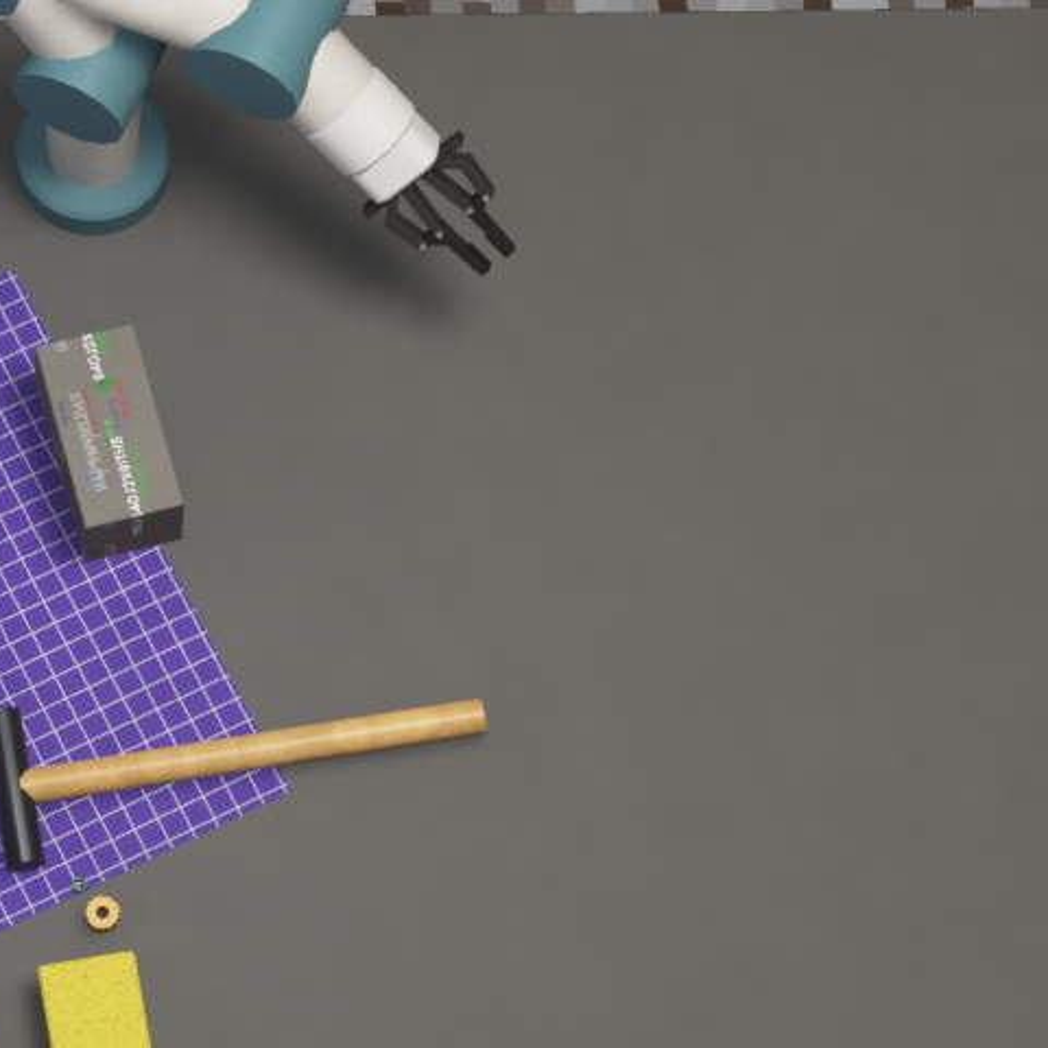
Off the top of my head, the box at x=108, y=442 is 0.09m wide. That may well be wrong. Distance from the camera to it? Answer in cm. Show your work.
True size ≈ 7.3 cm
Edges: (58, 456), (161, 428)
Apparent size = √((161 − 58)² + (456 − 428)²) = 107 px
Focal length ≈ 5050 px
Depth = focal length × true size / apparent size = 5050 × 7.3 / 107 = 344.5 cm
